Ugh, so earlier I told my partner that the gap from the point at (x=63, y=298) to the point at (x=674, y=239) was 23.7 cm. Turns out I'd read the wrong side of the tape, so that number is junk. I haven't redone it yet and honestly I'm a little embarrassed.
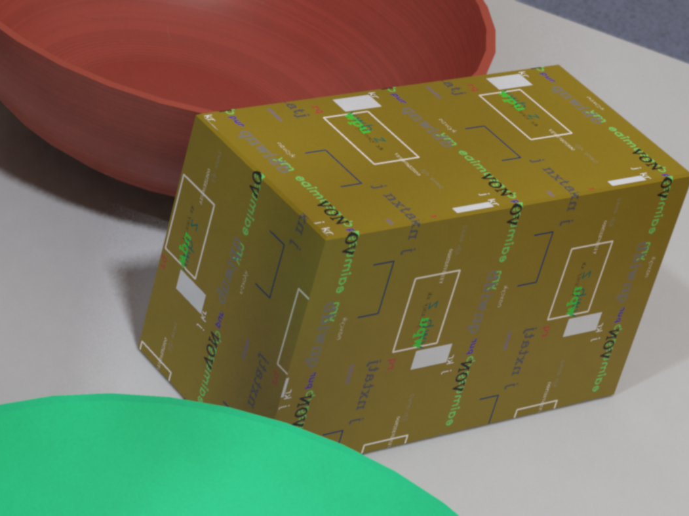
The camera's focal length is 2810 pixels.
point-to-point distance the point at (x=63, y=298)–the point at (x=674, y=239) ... 21.7 cm.
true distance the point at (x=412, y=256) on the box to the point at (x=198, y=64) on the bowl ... 21 cm.
